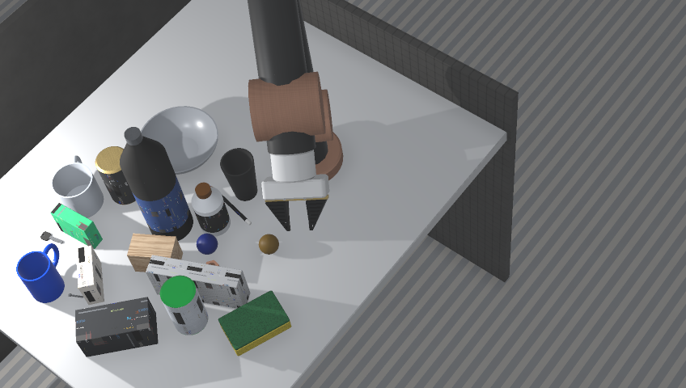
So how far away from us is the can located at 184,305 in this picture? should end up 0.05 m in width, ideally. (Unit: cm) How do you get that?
Real size ≈ 6.4 cm
Opposite edges: (168, 313), (200, 297)
Size in the image = √((200 - 168)² + (313 - 297)²) = 36 px
Focal length ≈ 1140 px
Distance from the camera = focal length · real size / size in the image = 1140 · 6.4 / 36 = 202.7 cm
